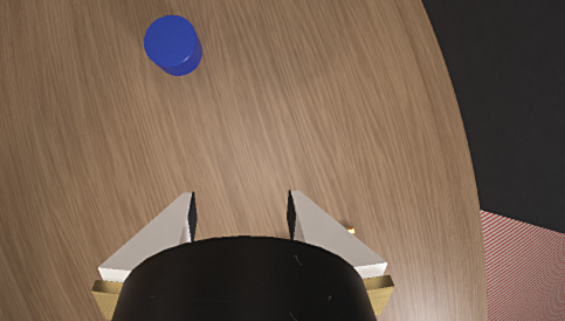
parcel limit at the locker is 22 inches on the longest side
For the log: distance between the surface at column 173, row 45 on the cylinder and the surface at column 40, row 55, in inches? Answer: roughly 6.2 inches
